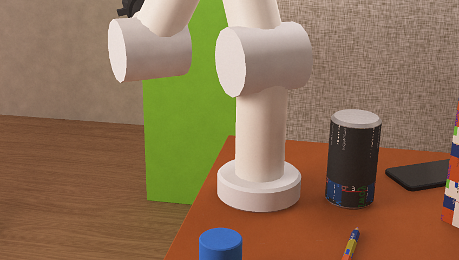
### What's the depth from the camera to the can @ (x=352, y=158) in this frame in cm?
Looks like 81.9 centimeters.

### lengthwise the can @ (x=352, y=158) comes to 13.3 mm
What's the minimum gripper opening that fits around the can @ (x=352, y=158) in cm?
It's about 6.4 centimeters across.

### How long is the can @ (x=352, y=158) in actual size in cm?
Roughly 13.3 centimeters. The 13.3 mm figure must have the wrong number or unit.

